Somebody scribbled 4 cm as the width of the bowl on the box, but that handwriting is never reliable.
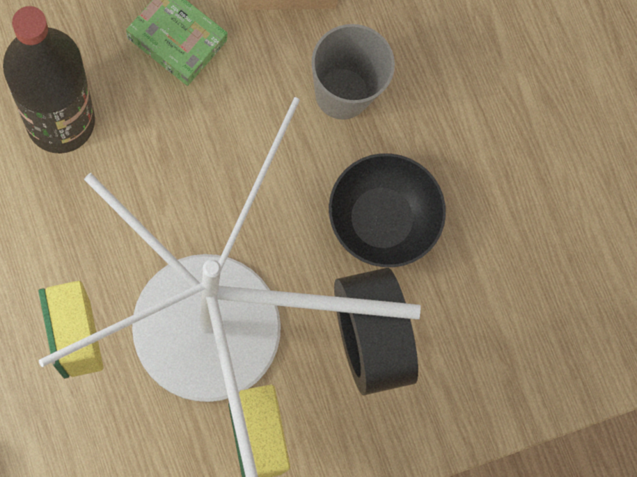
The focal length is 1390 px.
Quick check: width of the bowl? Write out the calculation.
Distance from the camera ~ 145.6 cm
Edge pixels: (345, 169), (428, 251)
Size in pixels = sqrt((428 - 345)**2 + (251 - 169)**2) = 117 px
Physical size = distance from the camera * size in pixels / focal length = 145.6 * 117 / 1390 = 12.3 cm
